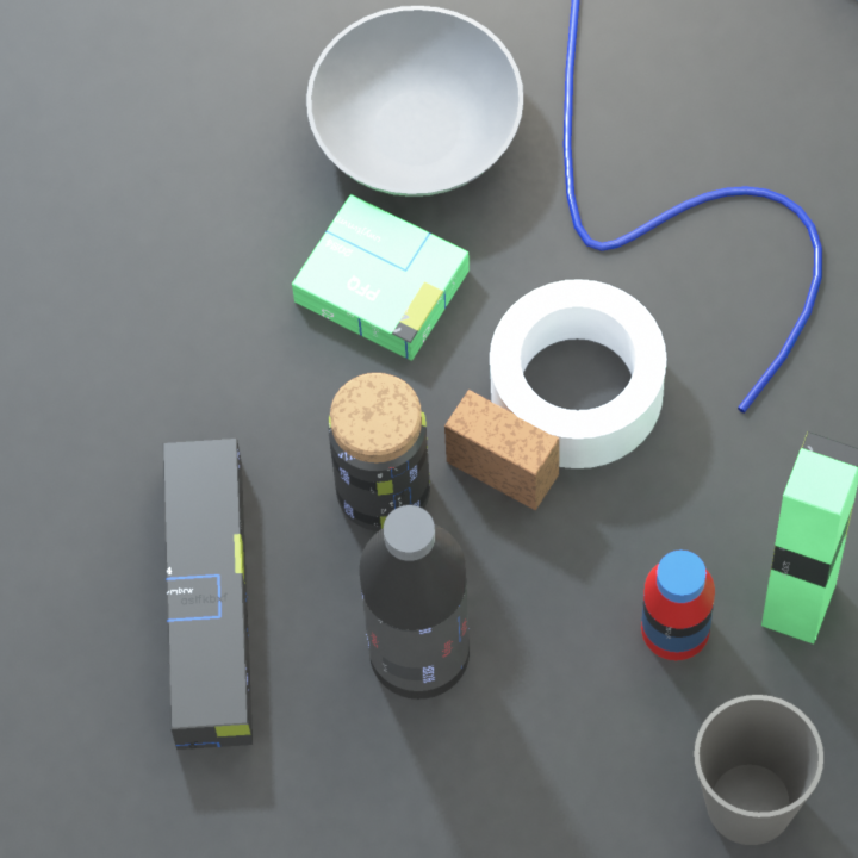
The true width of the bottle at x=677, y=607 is 4 centimeters.
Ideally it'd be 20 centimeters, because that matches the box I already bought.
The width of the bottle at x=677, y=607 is 4 centimeters.
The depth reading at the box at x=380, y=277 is 224 centimeters.
